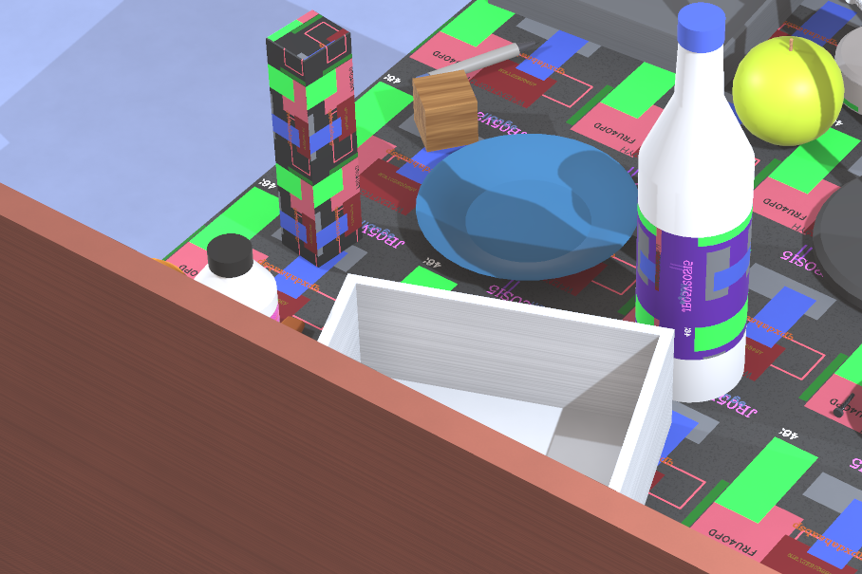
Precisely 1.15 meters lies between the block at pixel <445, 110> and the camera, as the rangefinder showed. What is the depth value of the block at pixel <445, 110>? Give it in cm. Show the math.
Depth = 115.0 cm (from the question)
Answer: 115.0 cm
